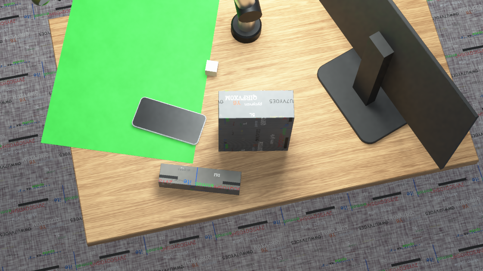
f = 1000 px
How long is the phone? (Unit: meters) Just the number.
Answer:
0.16
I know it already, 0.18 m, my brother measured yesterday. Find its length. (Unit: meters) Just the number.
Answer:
0.18
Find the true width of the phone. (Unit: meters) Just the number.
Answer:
0.09
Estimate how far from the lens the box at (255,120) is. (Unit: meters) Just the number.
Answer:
2.36
